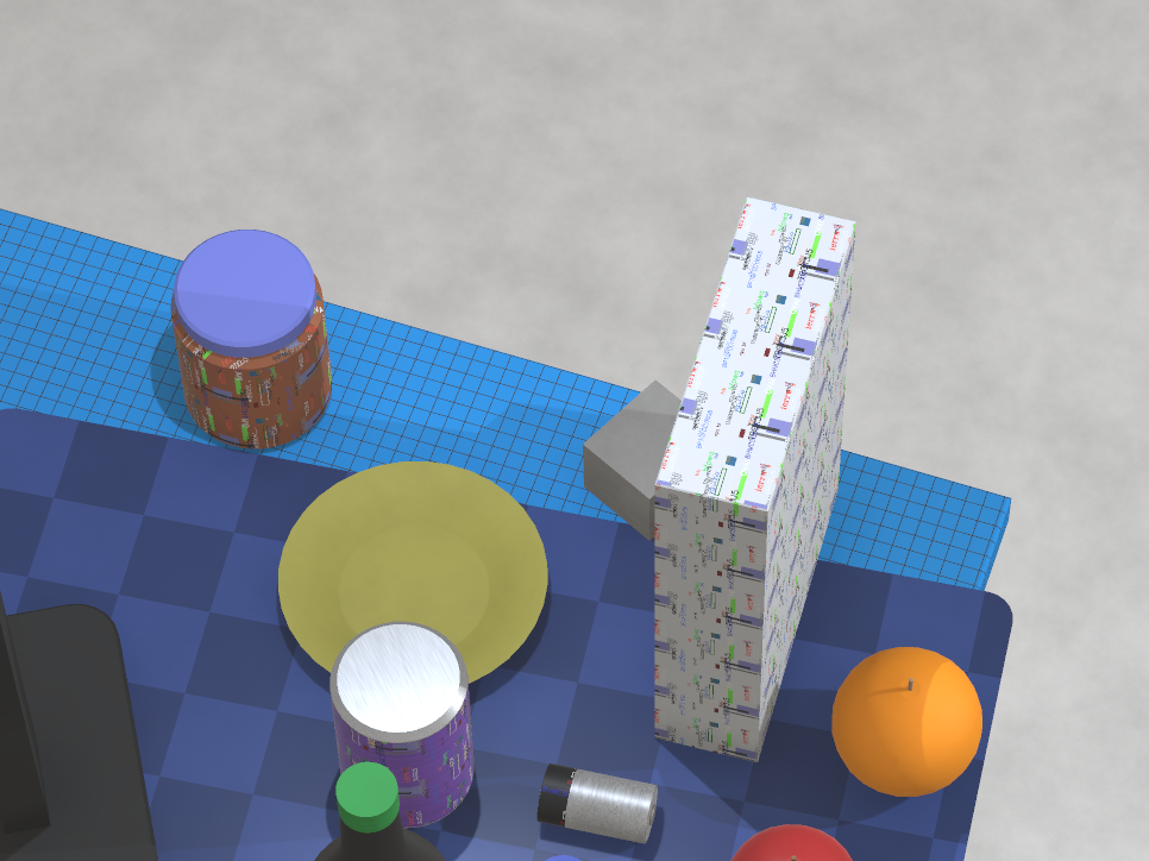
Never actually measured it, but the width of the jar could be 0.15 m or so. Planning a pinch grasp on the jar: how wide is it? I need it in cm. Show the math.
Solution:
Distance ≈ 265.6 cm
Endpoints: (178, 350), (324, 327)
Apparent span = sqrt((324 - 178)^2 + (350 - 327)^2) = 148 px
Focal length ≈ 4710 px
True span = distance * apparent span / focal length = 265.6 * 148 / 4710 = 8.3 cm
